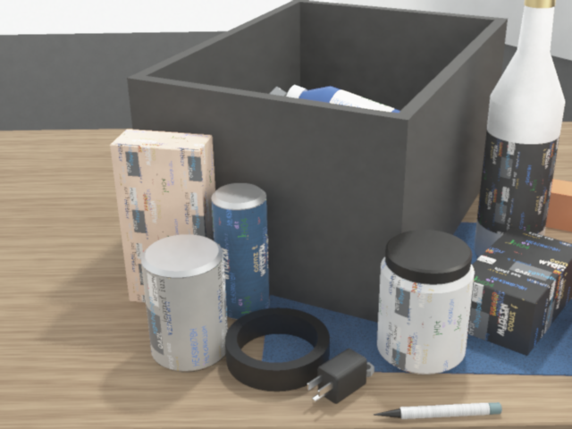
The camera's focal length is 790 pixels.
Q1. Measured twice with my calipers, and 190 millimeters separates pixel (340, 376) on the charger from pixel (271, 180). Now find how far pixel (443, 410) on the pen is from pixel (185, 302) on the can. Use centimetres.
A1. Roughly 21.8cm.

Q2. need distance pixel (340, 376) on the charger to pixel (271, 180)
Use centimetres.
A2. 19cm.

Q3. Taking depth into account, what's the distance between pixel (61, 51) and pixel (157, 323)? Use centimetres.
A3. Roughly 405.3cm.

